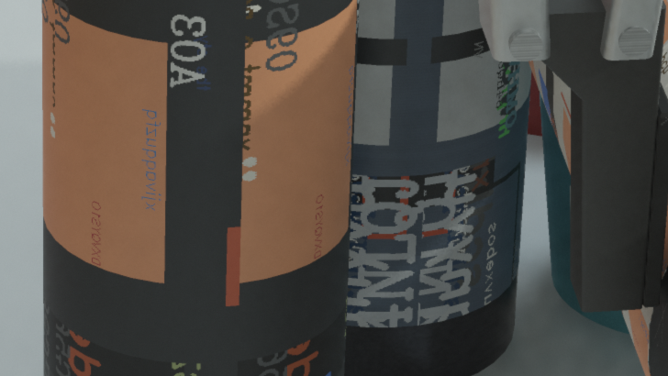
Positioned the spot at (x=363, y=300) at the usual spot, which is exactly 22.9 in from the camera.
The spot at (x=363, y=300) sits 22.9 in from the camera.
